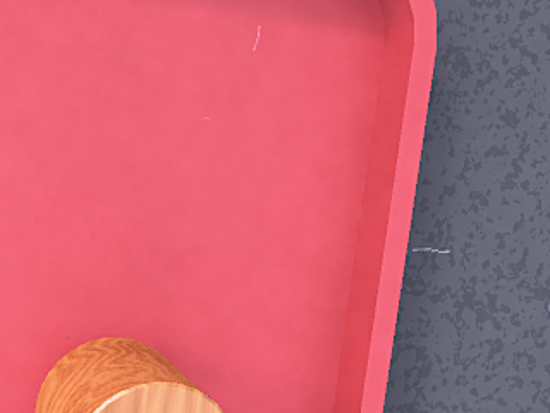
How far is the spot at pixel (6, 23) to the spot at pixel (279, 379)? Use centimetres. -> 9.7 cm
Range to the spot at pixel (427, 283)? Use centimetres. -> 23.9 cm
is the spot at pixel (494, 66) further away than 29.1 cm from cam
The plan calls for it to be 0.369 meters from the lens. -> no
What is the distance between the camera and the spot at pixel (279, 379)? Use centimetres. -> 22.3 cm
